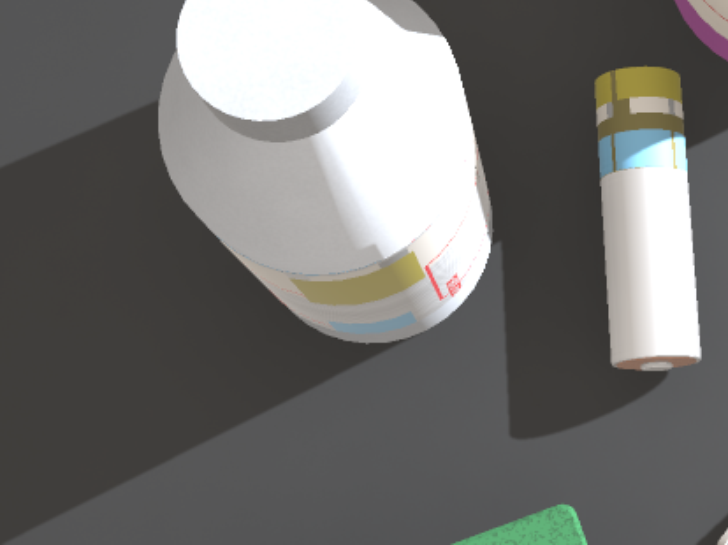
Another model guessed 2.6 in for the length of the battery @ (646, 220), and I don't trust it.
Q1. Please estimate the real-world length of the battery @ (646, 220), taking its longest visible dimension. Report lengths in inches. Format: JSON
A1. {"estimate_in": 2.8}

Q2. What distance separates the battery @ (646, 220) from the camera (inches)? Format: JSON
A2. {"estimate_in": 15.6}

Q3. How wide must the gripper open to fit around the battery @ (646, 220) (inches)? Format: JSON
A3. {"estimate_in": 0.8}

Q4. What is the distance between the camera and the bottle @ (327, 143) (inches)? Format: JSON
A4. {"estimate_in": 11.6}

